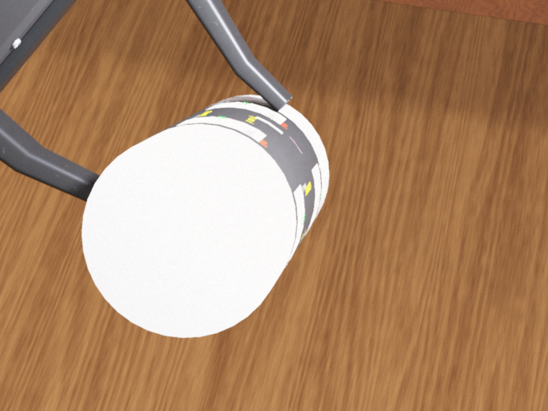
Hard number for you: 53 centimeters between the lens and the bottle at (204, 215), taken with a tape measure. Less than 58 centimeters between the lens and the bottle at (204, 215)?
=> Yep
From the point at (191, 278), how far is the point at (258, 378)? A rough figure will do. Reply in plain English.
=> Straight line: 121 centimeters.
